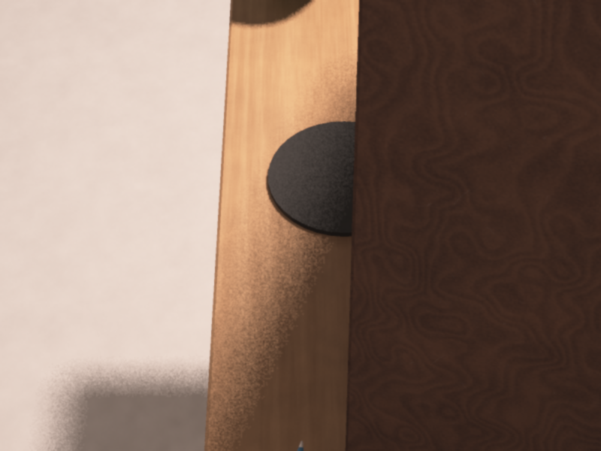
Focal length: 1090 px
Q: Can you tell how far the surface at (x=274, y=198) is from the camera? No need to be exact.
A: About 28 inches.
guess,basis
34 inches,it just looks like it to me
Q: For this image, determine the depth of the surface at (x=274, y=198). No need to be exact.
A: About 28 inches.
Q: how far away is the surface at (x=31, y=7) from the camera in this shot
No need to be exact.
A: About 74 inches.
